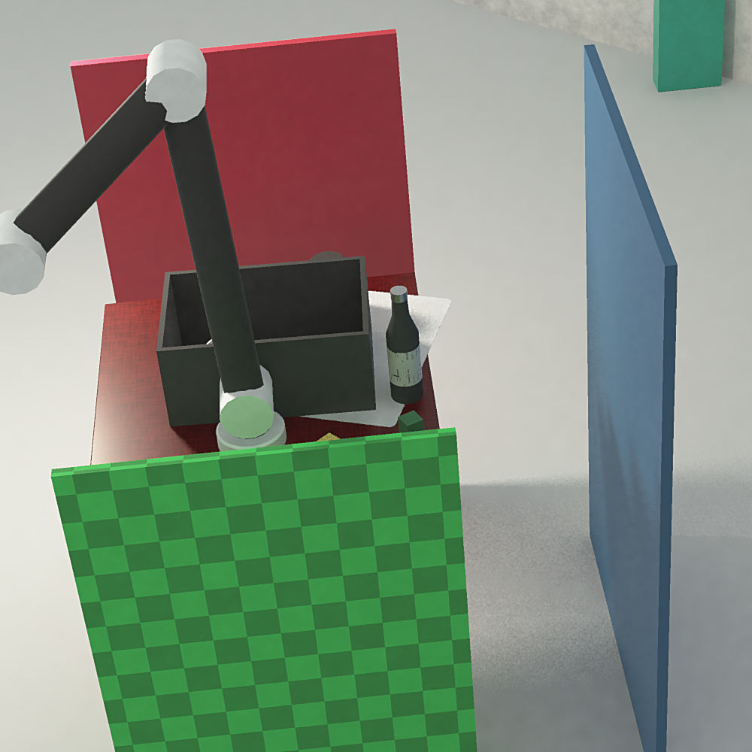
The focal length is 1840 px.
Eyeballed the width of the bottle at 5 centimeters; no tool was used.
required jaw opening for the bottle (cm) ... 6
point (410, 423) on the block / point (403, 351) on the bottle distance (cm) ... 13
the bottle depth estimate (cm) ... 331
